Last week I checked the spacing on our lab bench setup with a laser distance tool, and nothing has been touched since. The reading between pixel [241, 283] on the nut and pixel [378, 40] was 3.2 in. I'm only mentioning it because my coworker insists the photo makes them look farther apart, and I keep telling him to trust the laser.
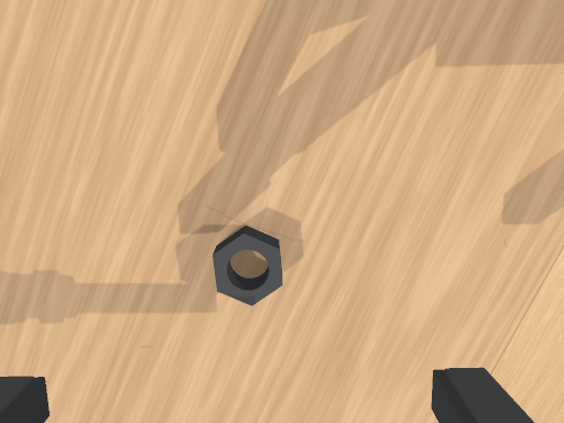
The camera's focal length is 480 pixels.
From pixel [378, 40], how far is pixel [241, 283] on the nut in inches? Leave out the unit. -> 3.2
